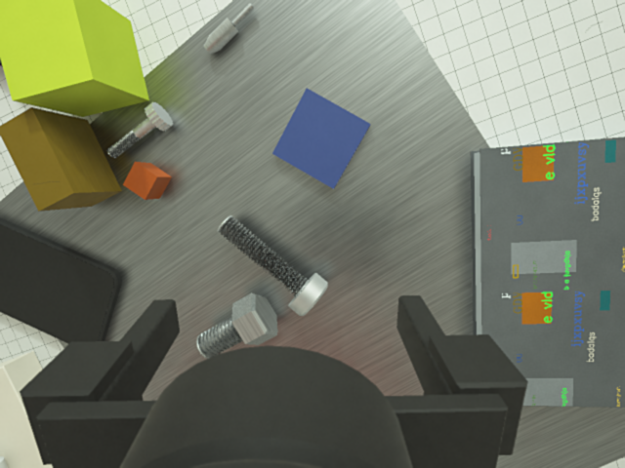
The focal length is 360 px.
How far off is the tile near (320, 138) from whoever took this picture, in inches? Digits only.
9.6
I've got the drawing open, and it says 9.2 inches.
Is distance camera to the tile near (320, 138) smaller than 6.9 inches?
no
